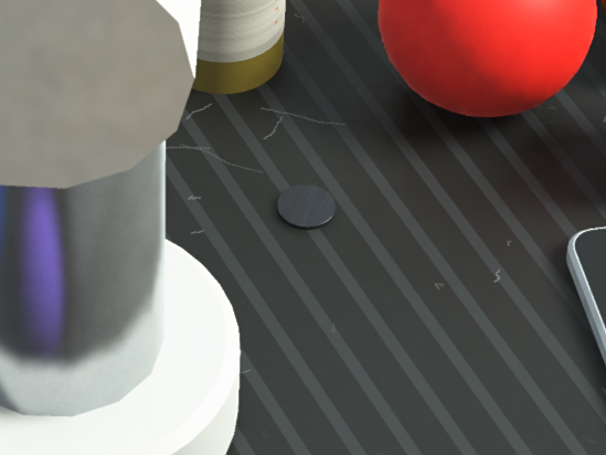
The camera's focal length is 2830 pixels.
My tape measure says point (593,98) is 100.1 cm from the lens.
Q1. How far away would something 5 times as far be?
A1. That would be 500.5 cm.

